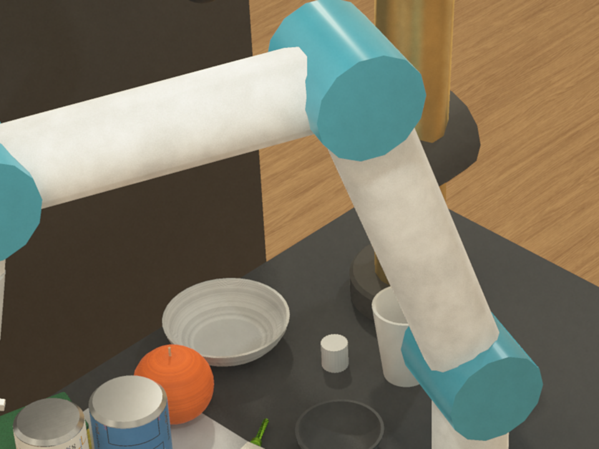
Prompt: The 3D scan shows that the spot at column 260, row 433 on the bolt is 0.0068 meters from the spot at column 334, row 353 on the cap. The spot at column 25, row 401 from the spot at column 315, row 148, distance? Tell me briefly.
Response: Approximately 1.36 meters.

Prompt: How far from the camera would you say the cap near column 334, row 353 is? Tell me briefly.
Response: Approximately 2.02 meters.

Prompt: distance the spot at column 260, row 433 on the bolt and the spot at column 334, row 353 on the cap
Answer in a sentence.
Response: That 0.0068 meters doesn't fit this picture. I'd estimate 0.13 meters.

